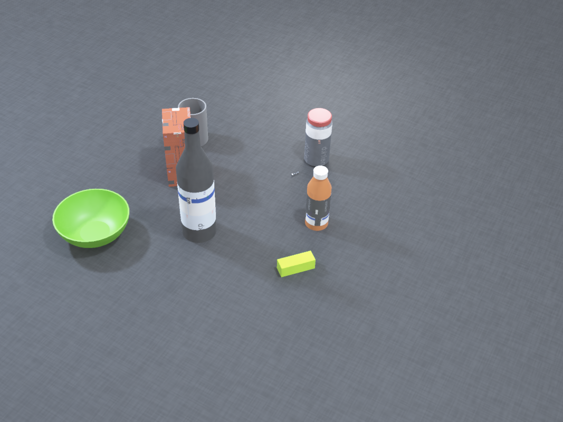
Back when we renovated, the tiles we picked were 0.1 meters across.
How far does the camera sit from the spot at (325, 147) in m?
1.78

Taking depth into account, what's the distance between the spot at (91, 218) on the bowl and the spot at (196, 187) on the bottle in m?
0.3

